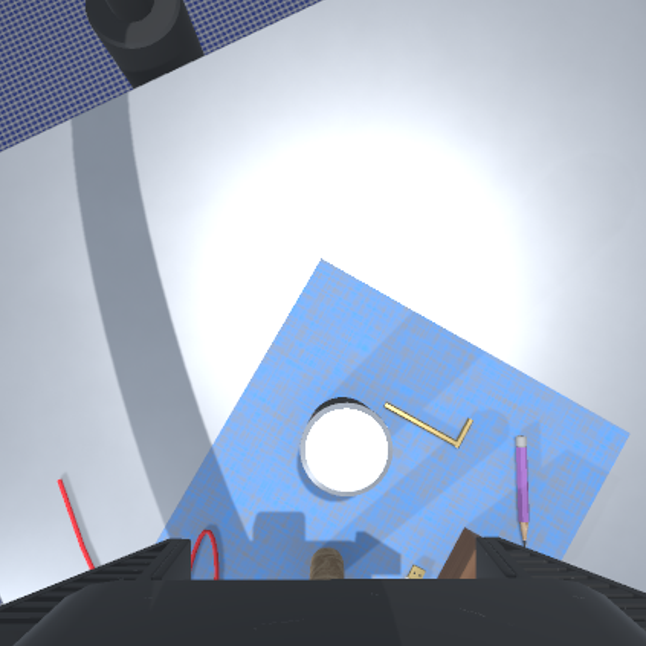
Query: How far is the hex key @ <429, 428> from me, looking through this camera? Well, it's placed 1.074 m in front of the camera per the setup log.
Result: 1.074 m
